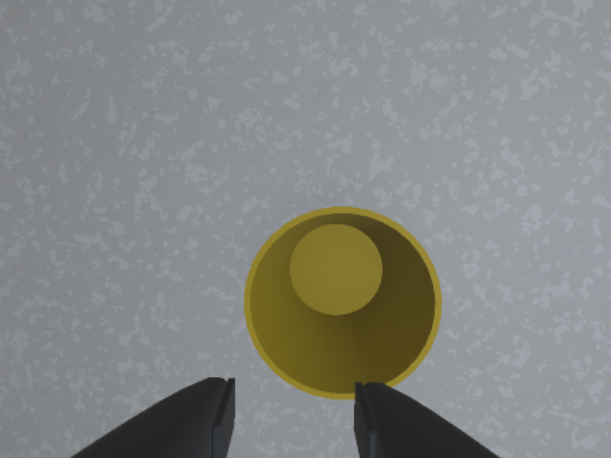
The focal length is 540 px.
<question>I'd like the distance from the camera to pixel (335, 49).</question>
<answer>0.331 metres</answer>
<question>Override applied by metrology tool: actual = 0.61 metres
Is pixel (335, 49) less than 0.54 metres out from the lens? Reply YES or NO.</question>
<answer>NO</answer>
